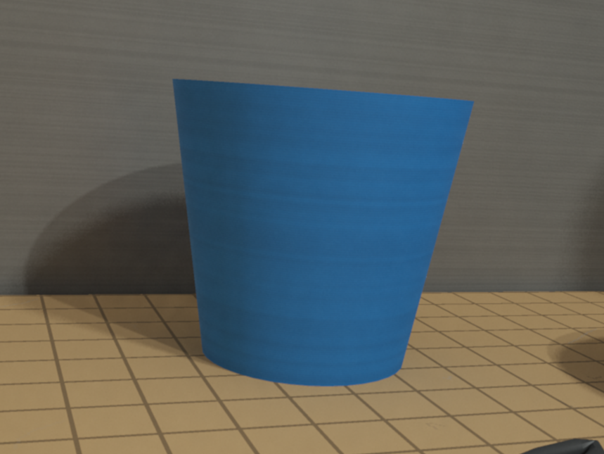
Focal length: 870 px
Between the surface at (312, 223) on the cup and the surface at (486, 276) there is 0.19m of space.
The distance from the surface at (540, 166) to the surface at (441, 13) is 0.09m.
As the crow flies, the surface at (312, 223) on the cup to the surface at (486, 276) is 0.19m.
